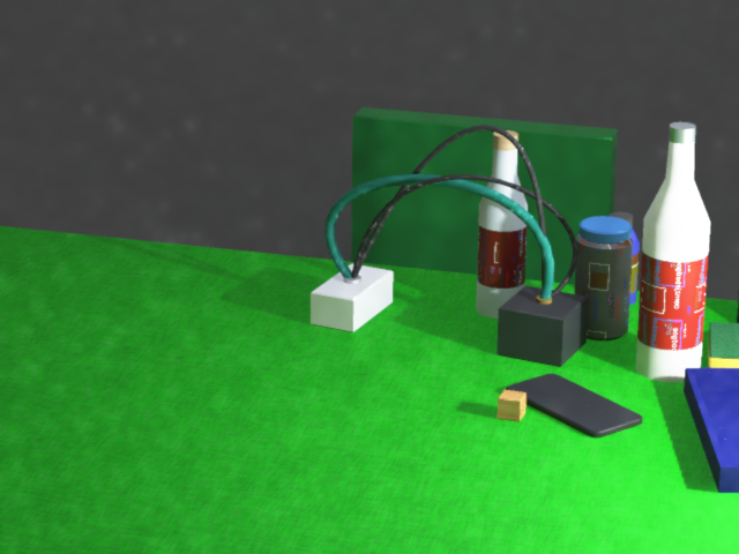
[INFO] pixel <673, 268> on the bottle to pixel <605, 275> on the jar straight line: 0.15 m
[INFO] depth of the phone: 2.67 m
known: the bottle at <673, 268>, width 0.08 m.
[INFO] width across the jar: 0.07 m
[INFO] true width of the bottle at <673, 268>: 0.08 m
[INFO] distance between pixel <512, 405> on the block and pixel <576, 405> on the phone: 0.09 m
